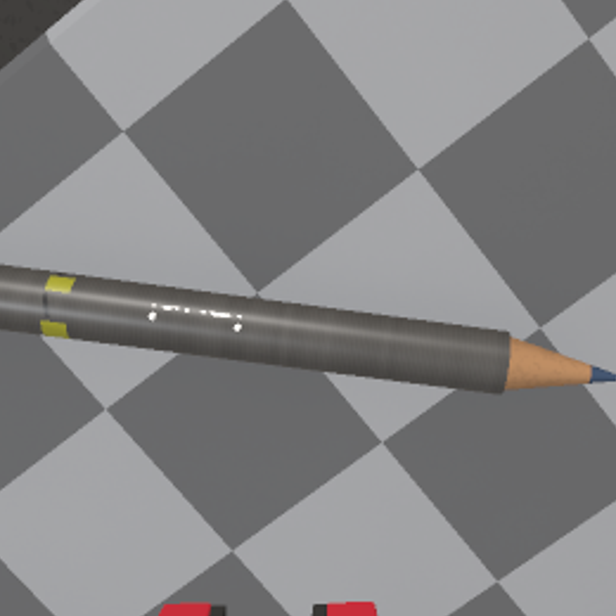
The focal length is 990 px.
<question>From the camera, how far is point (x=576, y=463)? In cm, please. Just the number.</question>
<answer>15.4</answer>
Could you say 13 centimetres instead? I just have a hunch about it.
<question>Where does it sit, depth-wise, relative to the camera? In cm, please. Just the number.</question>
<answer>15.4</answer>
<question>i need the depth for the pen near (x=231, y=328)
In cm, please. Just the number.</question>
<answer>14.3</answer>
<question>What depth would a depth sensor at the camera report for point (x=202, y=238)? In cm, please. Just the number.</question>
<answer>15</answer>
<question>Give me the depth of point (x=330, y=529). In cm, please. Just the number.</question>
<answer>16</answer>
